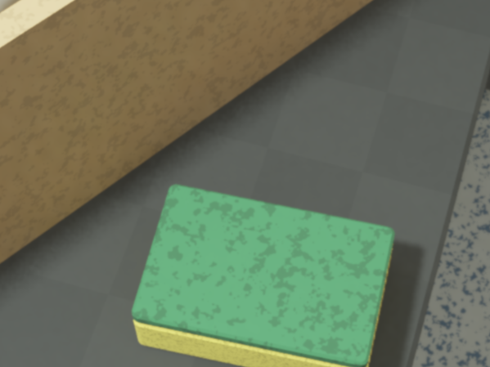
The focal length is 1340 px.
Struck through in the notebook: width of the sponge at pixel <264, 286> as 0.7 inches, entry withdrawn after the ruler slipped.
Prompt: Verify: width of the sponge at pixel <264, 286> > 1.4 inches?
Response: yes

